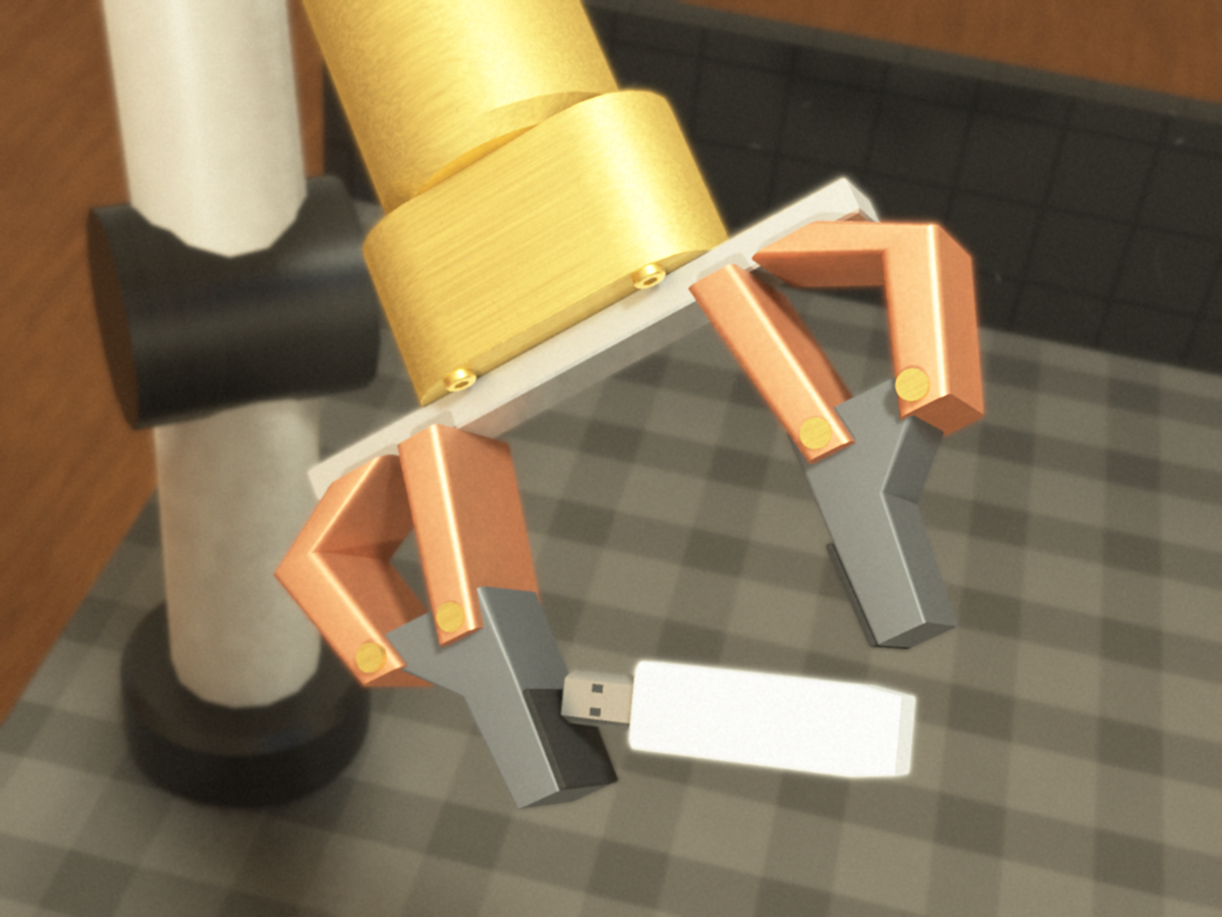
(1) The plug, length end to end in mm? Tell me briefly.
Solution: Along its longest axis, the plug measures 53 mm.
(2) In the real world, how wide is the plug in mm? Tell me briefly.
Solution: Edge to edge, the plug spans 13 mm.
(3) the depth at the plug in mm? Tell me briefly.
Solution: The distance between the lens and the plug is 271 mm.
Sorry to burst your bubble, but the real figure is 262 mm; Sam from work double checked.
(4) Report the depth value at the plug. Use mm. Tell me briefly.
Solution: The plug is at a depth of 262 mm.
